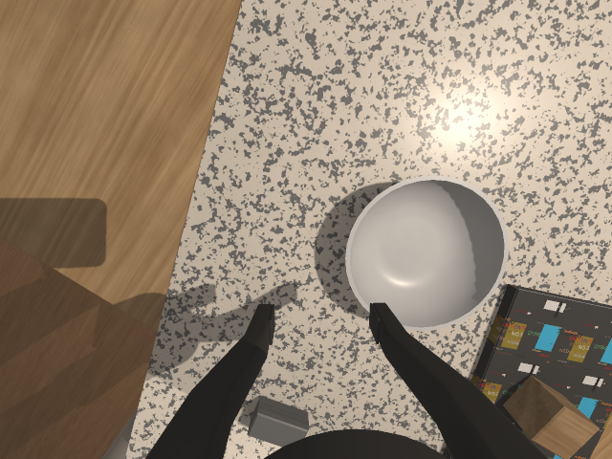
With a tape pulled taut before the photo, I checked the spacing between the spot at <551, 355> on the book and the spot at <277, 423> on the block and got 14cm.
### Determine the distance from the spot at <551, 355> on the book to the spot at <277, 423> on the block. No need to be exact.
14cm

